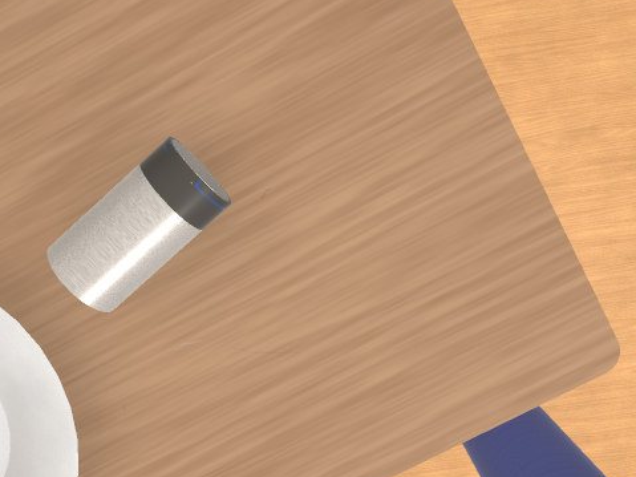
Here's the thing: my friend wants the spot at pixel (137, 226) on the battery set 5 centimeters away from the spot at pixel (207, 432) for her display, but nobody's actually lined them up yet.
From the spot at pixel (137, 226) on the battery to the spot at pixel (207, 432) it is 9.6 centimeters.
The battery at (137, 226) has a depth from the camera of 21.7 centimeters.
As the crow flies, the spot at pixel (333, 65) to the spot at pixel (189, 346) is 12.5 centimeters.
